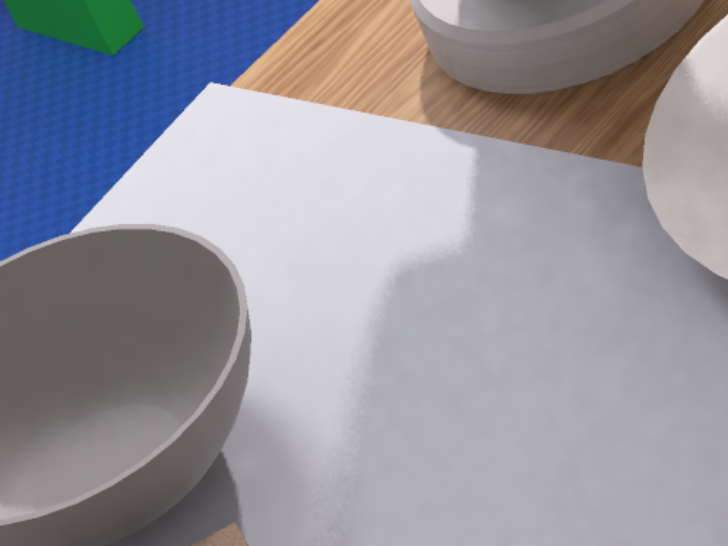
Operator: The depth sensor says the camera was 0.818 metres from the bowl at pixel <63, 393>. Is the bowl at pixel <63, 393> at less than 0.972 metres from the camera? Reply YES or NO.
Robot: YES
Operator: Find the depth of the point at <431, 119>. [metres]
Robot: 0.869 metres
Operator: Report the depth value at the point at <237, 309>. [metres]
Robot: 0.775 metres
